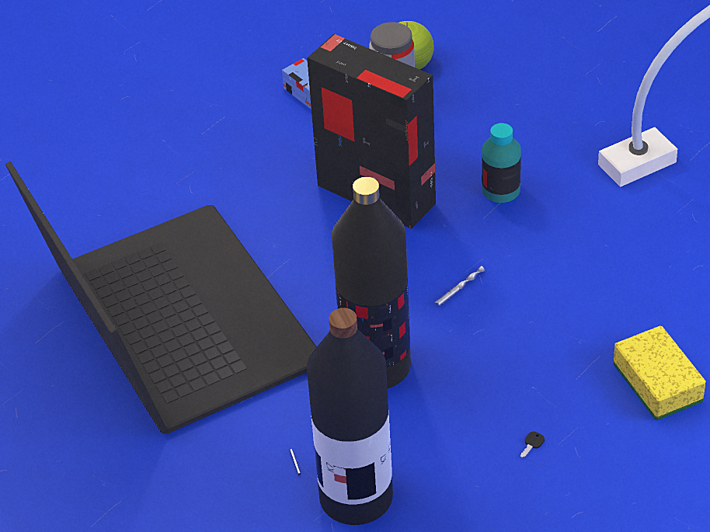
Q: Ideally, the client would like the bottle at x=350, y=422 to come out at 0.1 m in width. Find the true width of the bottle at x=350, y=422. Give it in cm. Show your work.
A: Depth ≈ 209.9 cm
Edge pixels: (312, 419), (388, 412)
Apparent size = √((388 - 312)² + (419 - 412)²) = 76 px
Focal length ≈ 1870 px
True size = depth · apparent size / focal length = 209.9 · 76 / 1870 = 8.5 cm
